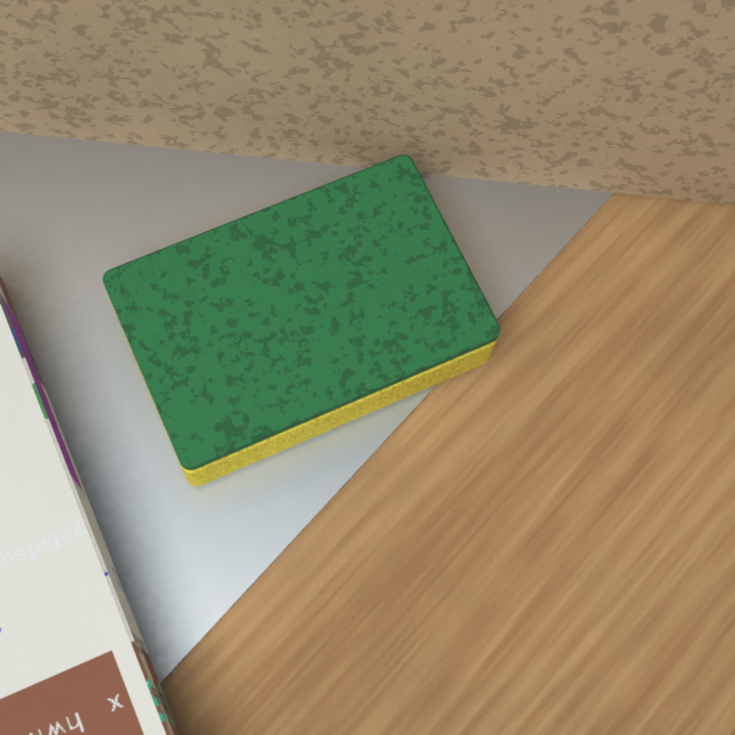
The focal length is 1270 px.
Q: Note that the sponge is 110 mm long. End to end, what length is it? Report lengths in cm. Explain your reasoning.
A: Real size = 11.0 cm (your figure)
Answer: 11.0 cm
